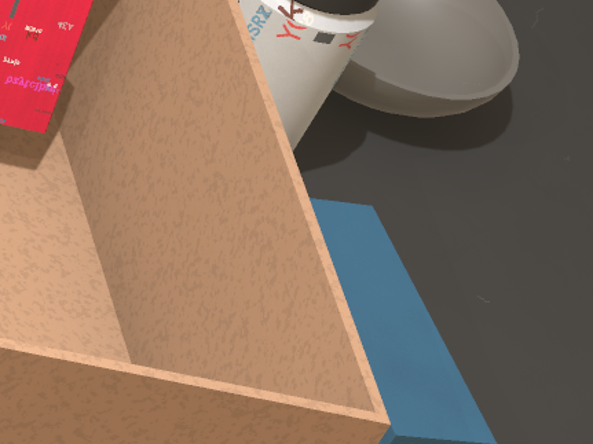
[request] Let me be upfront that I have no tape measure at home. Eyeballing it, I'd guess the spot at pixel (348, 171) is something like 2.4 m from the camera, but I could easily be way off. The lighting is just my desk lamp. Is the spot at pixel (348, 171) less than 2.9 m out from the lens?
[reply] yes
